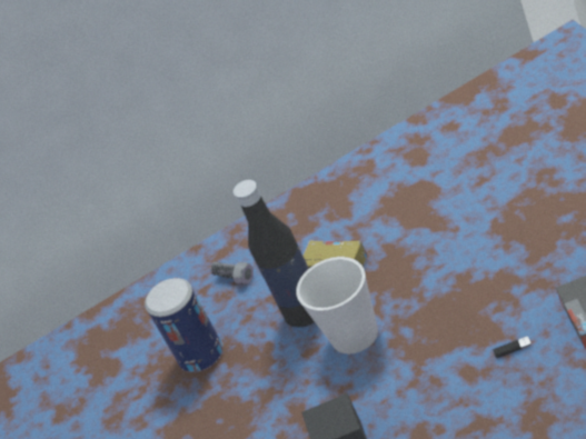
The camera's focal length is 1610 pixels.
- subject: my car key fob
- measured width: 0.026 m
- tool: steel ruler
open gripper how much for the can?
0.06 m
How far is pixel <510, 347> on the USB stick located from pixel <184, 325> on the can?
0.42 m
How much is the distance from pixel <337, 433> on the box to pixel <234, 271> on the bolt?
0.39 m
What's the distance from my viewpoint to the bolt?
2.22 m
